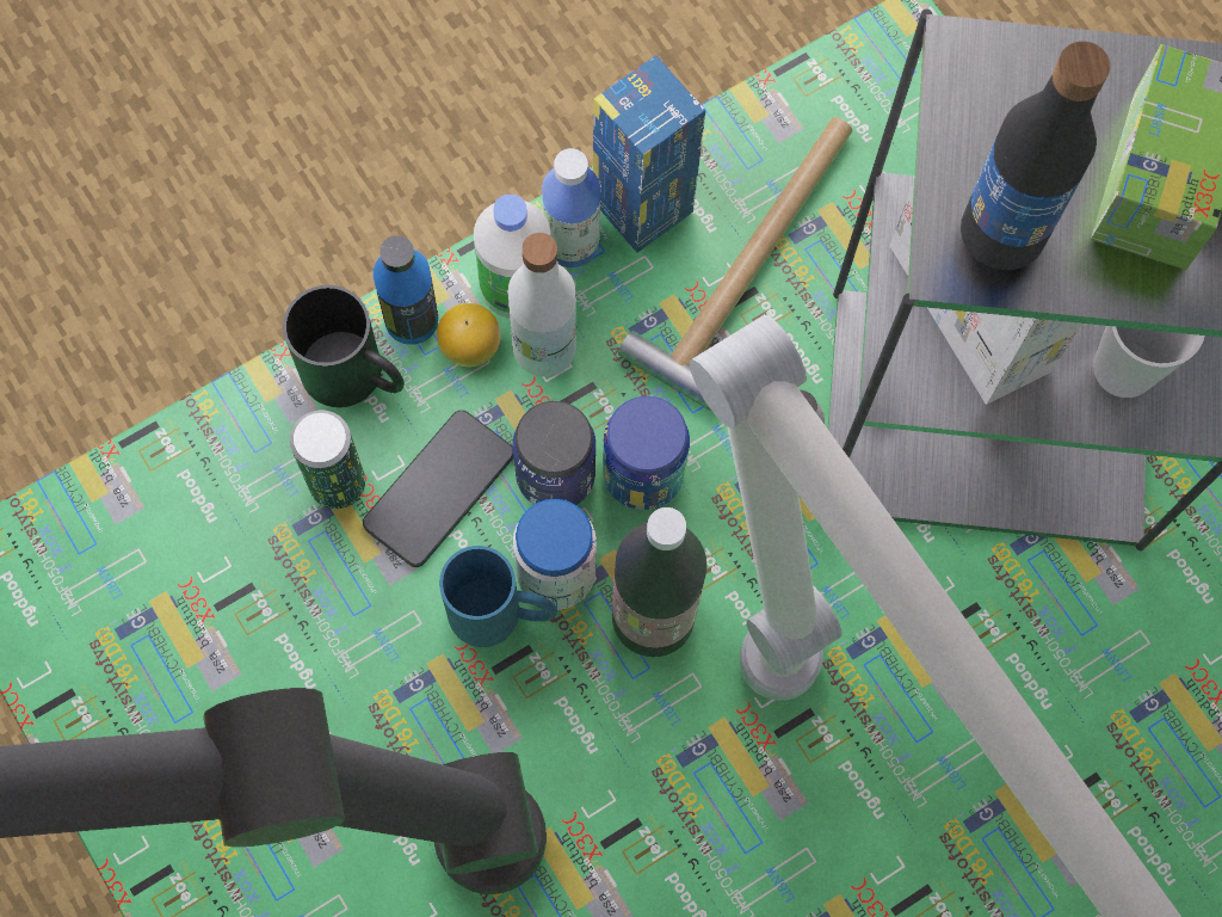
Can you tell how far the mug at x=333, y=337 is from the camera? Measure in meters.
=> 1.89 metres
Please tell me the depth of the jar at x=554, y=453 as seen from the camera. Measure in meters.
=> 1.75 metres
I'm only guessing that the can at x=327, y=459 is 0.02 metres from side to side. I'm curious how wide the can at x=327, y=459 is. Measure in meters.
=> 0.05 metres
